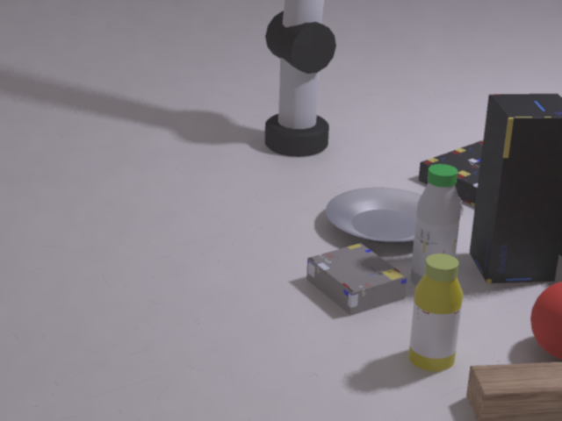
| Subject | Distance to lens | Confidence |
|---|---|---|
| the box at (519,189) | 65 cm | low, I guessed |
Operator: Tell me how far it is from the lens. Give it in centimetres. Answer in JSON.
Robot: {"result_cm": 110.3}
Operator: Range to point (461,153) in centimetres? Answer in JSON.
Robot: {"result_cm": 140.7}
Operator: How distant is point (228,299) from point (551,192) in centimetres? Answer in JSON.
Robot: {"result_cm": 35.7}
